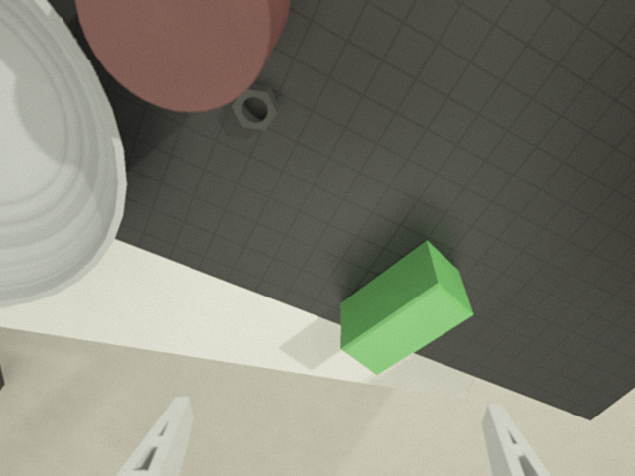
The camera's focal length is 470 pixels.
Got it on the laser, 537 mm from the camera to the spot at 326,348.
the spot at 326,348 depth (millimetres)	537
